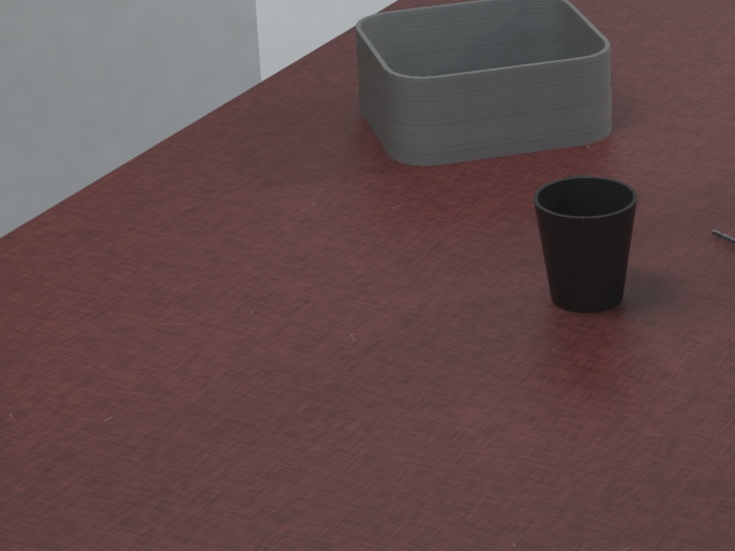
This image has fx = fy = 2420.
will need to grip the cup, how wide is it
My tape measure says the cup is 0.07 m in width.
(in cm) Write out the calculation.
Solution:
Real size ~ 7.0 cm (as stated)
There's nothing to calculate: the width is 7.0 cm.
